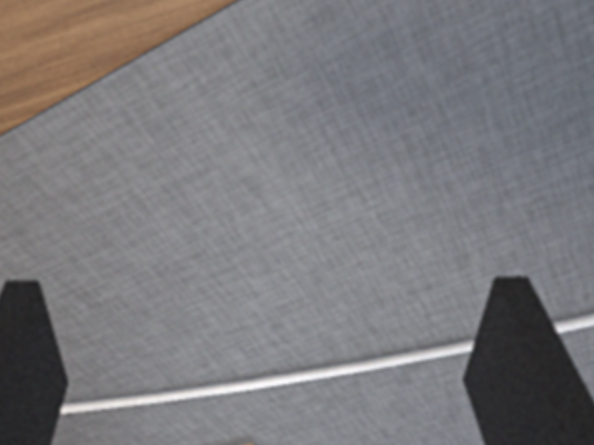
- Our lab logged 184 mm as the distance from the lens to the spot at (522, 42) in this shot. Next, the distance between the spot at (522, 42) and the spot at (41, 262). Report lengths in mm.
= 178
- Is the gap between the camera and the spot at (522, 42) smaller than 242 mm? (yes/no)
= Yes.
